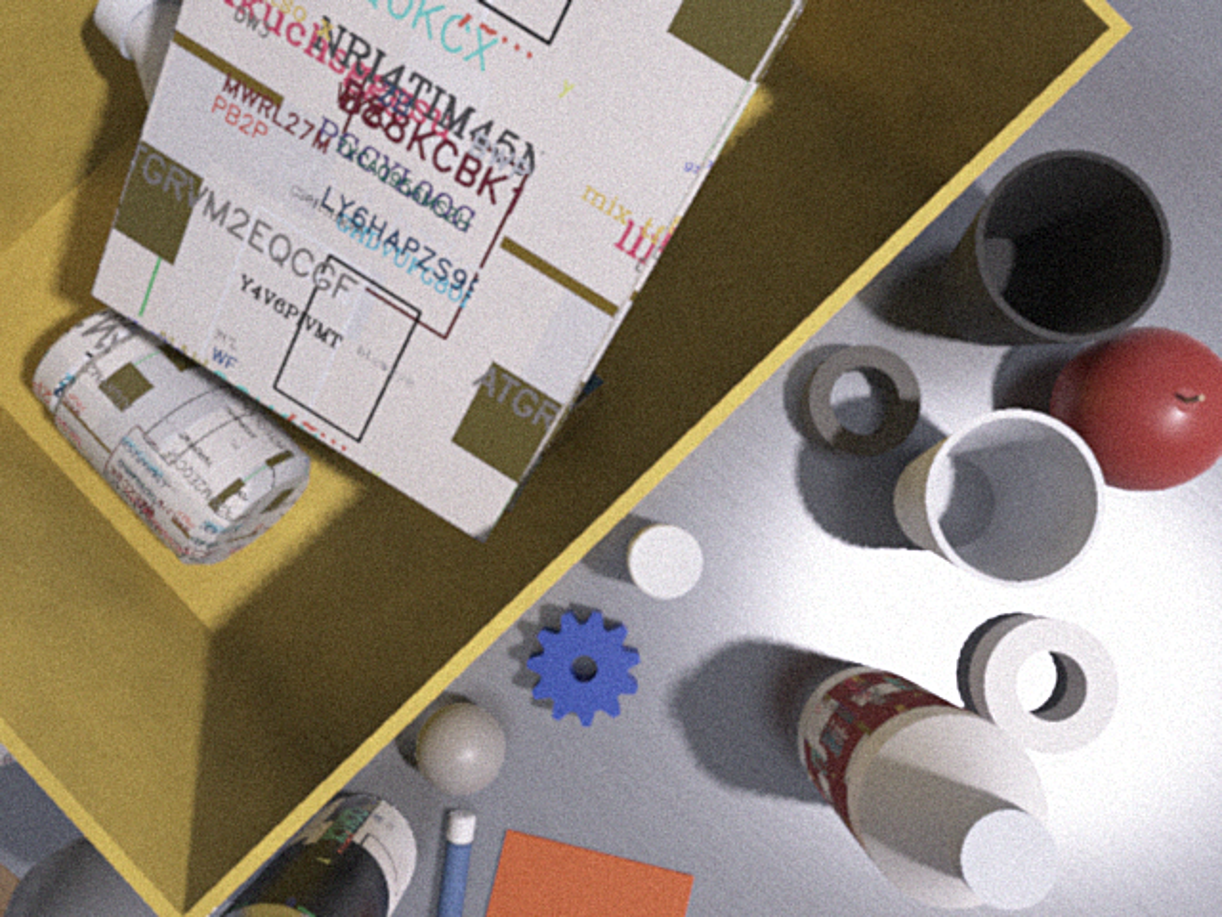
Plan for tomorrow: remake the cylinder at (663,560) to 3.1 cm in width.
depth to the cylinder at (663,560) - 41.5 cm
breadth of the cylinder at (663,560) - 3.2 cm
